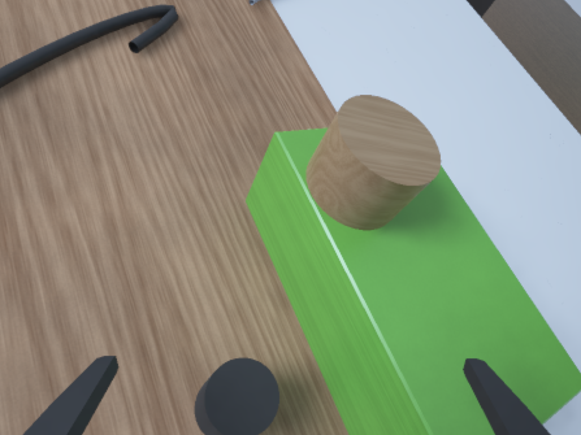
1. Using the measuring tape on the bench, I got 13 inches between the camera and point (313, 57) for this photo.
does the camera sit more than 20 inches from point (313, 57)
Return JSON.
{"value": false}
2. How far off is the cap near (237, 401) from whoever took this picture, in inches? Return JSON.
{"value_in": 5.5}
